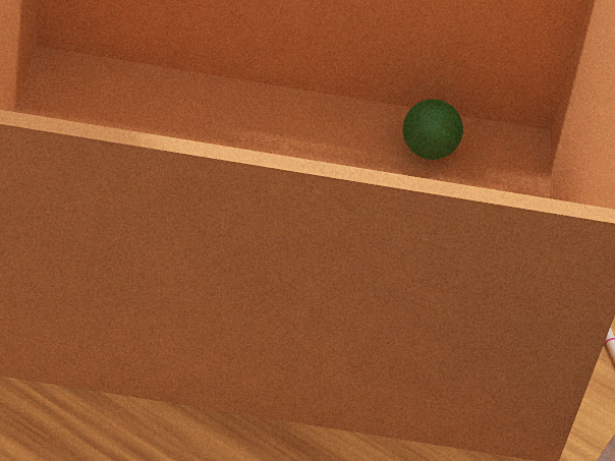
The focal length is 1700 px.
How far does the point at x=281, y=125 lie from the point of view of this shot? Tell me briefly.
Maybe 1.209m.
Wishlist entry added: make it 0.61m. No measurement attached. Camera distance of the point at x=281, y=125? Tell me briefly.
Around 1.209m.
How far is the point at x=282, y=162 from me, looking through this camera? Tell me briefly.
It's roughly 0.884m from the lens.
